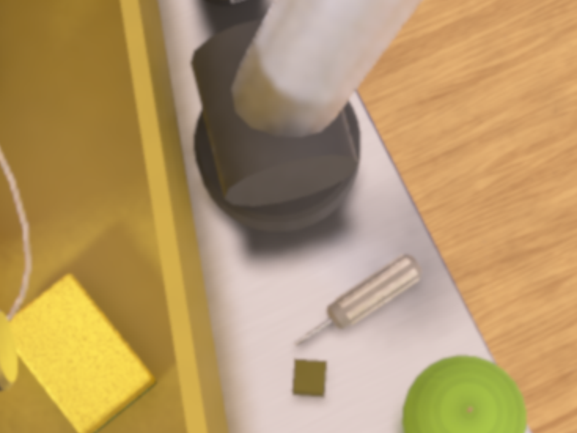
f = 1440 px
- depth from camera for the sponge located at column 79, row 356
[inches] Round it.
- 39 inches
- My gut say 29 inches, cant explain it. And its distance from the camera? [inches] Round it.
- 39 inches
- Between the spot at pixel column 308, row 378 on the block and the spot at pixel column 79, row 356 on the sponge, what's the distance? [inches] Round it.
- 6 inches
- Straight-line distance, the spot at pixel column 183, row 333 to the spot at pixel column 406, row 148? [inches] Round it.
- 41 inches
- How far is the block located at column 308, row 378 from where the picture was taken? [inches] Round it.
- 39 inches
